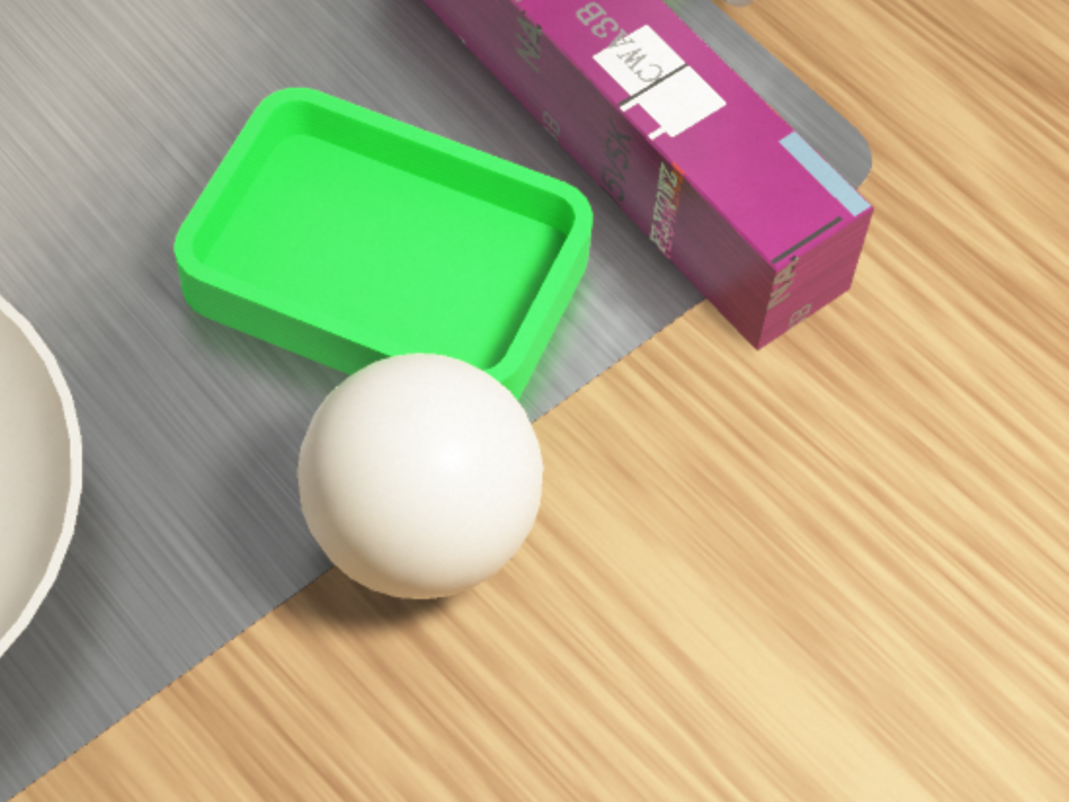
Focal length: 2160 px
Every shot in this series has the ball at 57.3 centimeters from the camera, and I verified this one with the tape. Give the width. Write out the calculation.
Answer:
Distance from the camera = 57.3 cm (as stated)
Edges: (299, 476), (541, 476)
Size in pixels = 541 - 299 = 242 px
Physical size = distance from the camera · size in pixels / focal length = 57.3 · 242 / 2160 = 6.4 cm
